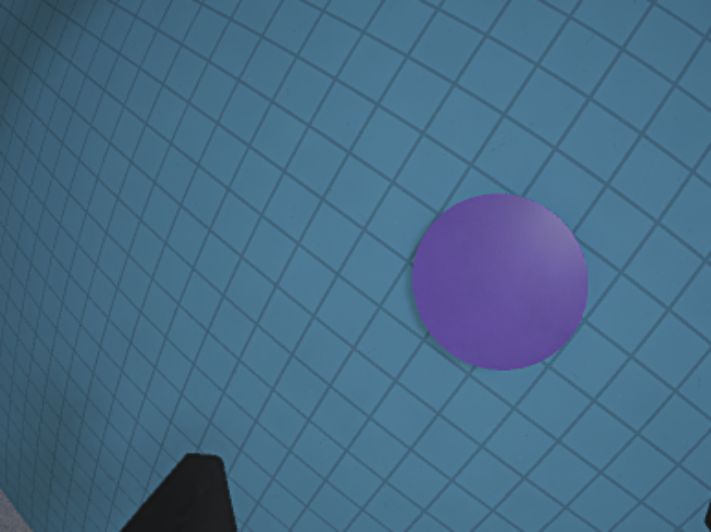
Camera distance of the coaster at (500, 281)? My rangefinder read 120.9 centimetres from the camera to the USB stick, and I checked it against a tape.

roughly 28.8 centimetres

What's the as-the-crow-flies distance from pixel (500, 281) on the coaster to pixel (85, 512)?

roughly 54.5 centimetres

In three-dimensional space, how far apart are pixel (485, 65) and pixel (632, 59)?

roughly 8.1 centimetres

